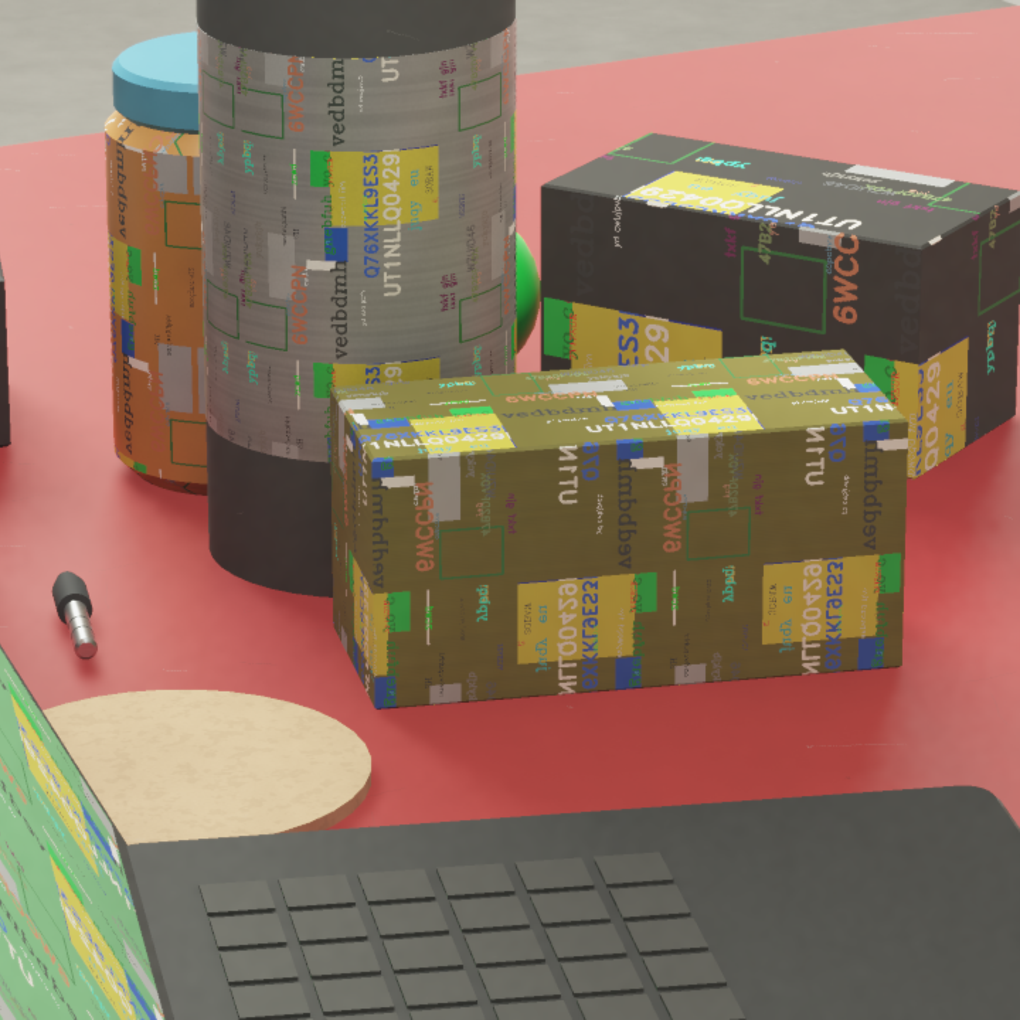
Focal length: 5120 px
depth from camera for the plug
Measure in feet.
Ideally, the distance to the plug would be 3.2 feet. 4.6
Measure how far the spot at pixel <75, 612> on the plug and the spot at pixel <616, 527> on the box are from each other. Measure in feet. 0.5
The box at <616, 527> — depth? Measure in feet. 4.4
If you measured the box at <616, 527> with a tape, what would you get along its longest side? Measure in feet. 0.5
